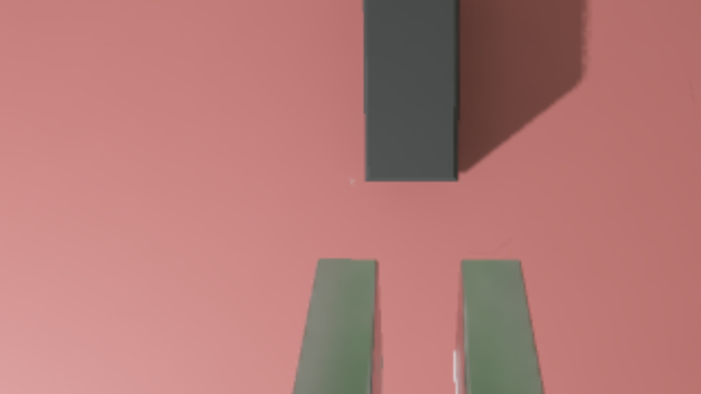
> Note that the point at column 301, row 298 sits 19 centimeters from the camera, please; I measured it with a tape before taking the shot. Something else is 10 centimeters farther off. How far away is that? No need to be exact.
29 centimeters
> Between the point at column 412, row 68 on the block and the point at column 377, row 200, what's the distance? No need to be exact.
Approx. 3 centimeters
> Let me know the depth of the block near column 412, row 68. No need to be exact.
Approx. 17 centimeters
